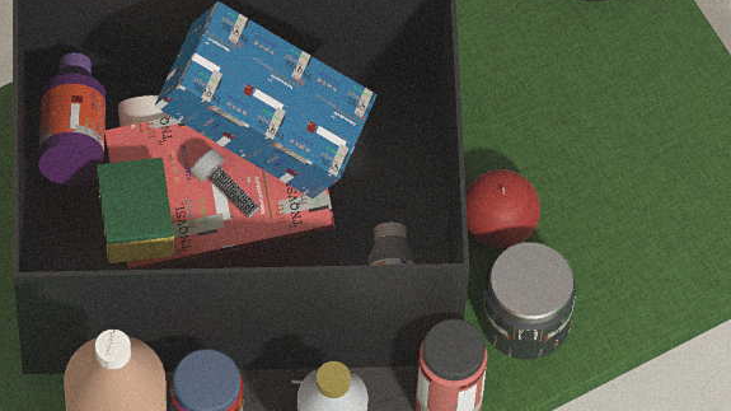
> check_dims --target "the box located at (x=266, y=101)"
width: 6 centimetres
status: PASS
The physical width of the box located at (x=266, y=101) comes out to 6 centimetres.
